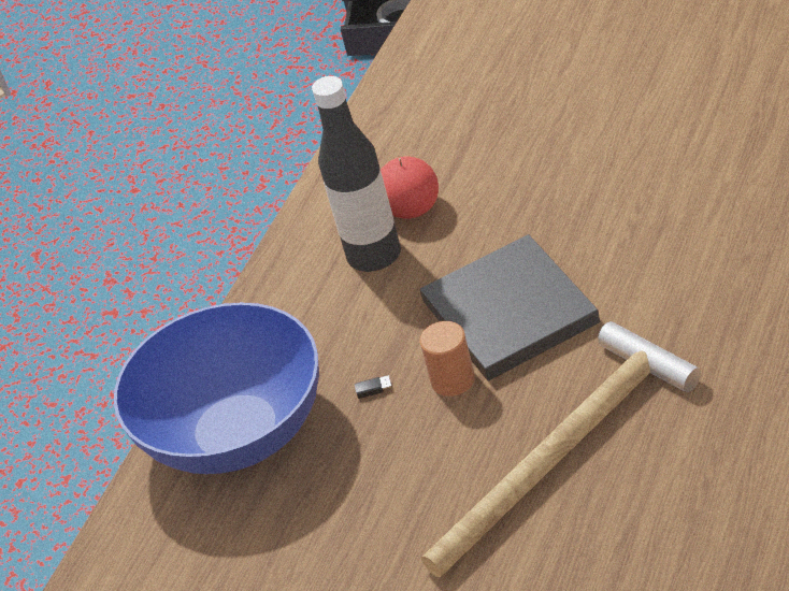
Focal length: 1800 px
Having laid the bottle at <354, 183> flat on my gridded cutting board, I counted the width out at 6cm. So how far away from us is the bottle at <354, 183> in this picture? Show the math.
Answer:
Real size = 6.0 cm, as given
Edge pixels: (324, 181), (379, 166)
Size in the image = √((379 − 324)² + (181 − 166)²) = 57 px
Distance from the camera = focal length × real size ÷ size in the image = 1800 × 6.0 ÷ 57 = 189.5 cm
